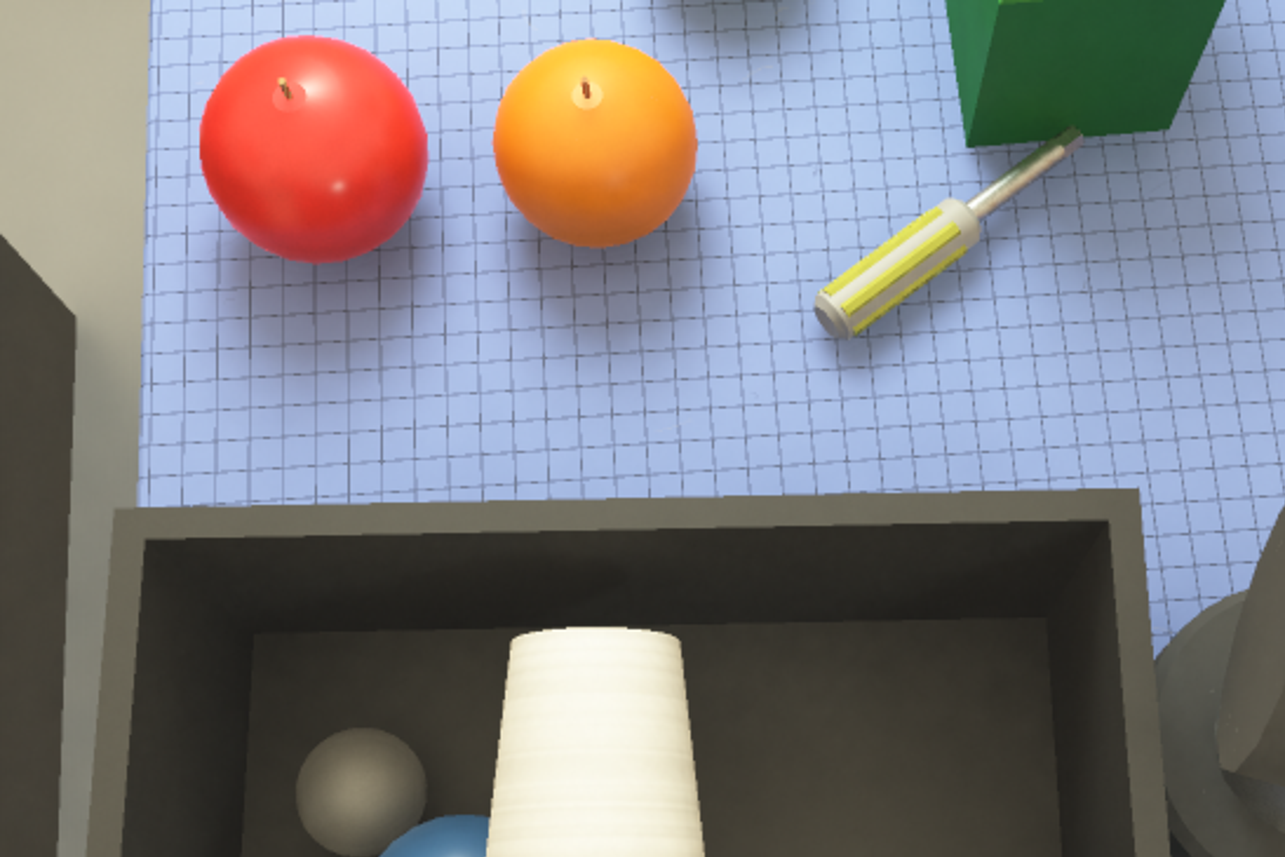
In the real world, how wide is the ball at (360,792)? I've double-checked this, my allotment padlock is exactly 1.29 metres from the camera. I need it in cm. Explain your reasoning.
Depth ≈ 58.1 cm
Edge pixels: (308, 832), (410, 749)
Apparent span = √((410 - 308)² + (832 - 749)²) = 132 px
Focal length ≈ 1780 px
Physical span = depth × apparent span / focal length = 58.1 × 132 / 1780 = 4.3 cm
